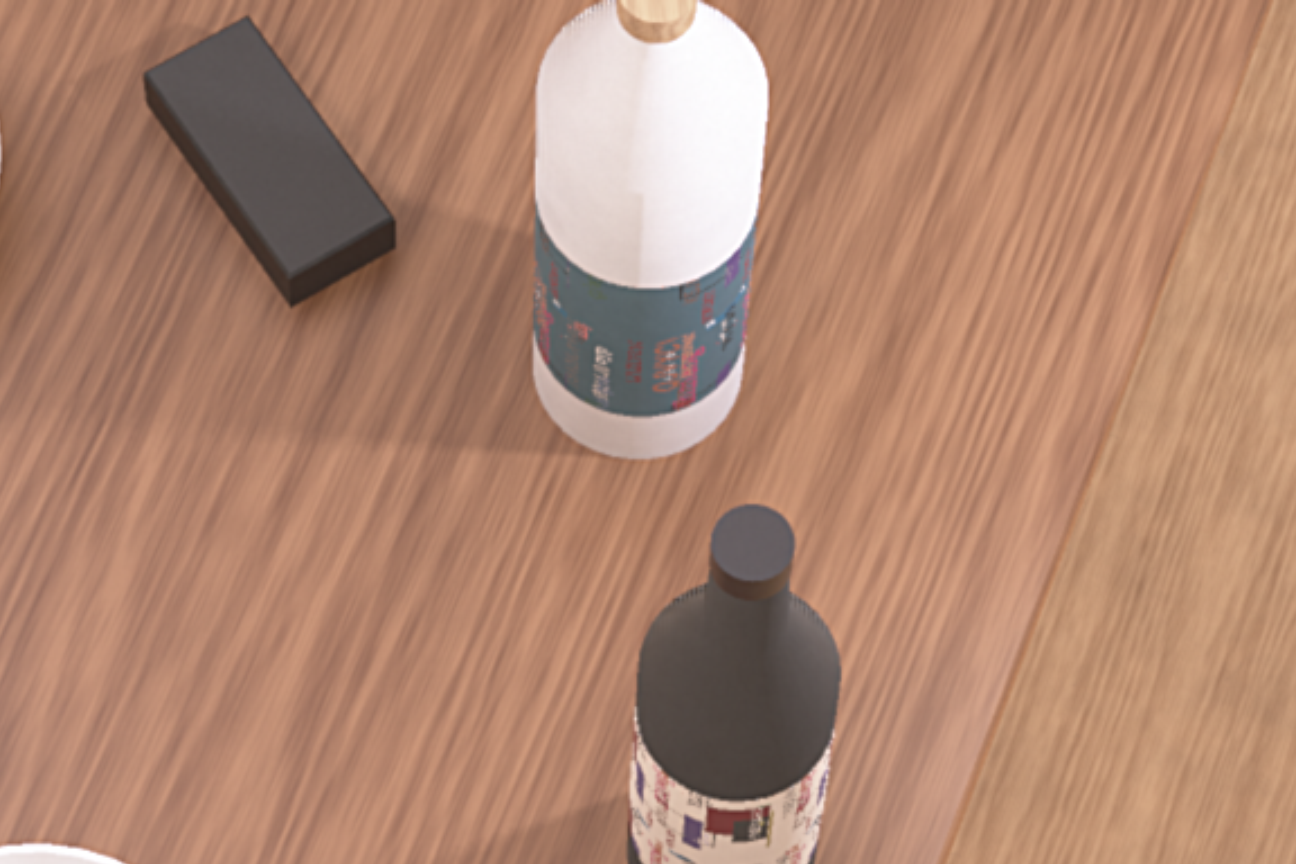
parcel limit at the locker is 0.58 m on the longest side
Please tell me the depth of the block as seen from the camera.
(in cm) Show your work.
True span: about 5.7 cm
Edges: (214, 199), (324, 121)
Span in pixels = sqrt((324 - 214)^2 + (199 - 121)^2) = 135 px
Focal length: about 5470 px
Depth = focal length * true span / span in pixels = 5470 * 5.7 / 135 = 231.0 cm
